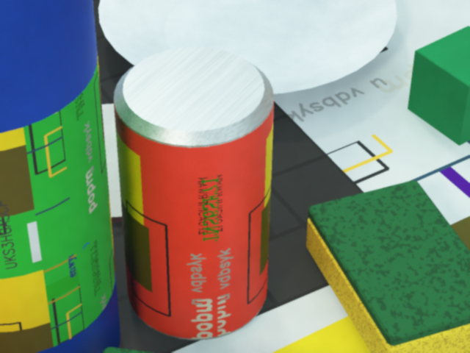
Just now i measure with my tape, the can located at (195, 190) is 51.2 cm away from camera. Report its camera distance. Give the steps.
Distance = 51.2 cm (from the question)
There's nothing to calculate: the depth is 51.2 cm.
